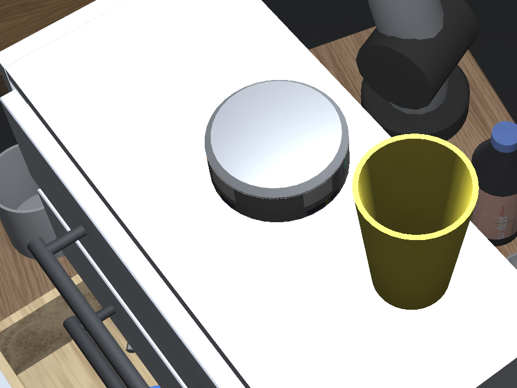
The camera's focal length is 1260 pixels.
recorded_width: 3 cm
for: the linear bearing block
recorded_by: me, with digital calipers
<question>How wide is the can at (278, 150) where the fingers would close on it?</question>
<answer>Around 8.3 cm</answer>
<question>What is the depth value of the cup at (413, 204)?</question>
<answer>Around 70.4 cm</answer>
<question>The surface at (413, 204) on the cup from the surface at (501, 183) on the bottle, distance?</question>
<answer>Around 58.9 cm</answer>
